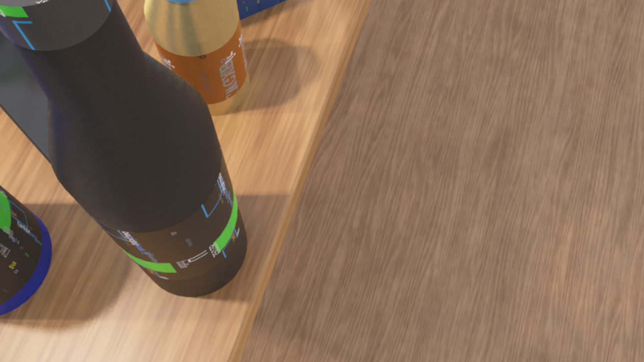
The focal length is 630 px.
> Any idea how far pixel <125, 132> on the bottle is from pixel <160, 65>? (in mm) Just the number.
30
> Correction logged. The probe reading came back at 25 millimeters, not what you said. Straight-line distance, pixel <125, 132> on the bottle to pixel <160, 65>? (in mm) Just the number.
25
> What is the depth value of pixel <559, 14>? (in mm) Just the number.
1150
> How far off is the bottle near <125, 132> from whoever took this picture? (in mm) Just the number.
163
